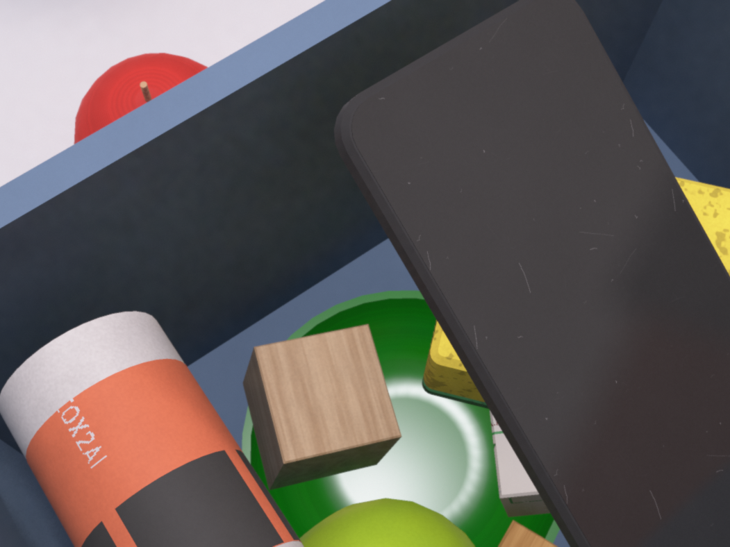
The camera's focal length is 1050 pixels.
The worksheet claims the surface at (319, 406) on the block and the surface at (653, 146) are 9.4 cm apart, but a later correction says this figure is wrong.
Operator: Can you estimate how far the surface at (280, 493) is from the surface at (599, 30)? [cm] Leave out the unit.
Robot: 19.9
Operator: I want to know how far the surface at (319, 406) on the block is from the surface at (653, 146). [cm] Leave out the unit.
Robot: 13.4
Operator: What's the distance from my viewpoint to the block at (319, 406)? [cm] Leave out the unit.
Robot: 33.2
